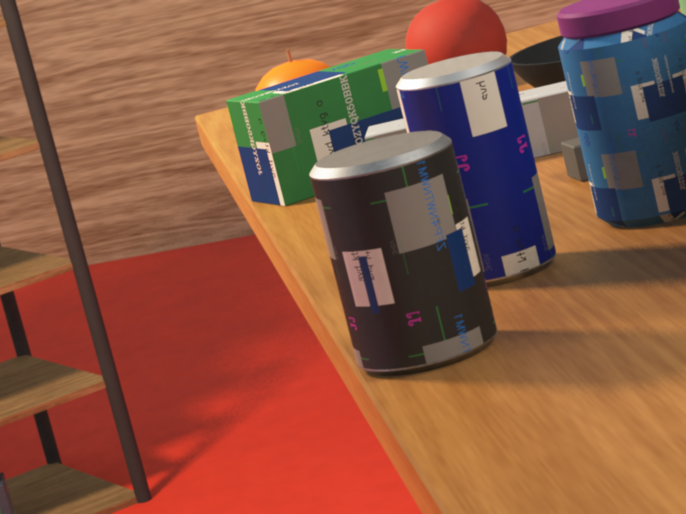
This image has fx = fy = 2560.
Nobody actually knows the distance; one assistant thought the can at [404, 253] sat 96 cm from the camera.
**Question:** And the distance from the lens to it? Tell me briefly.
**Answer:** The camera is 127 cm from the can at [404, 253].

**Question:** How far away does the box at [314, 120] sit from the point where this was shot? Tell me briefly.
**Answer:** Somewhere near 182 cm.

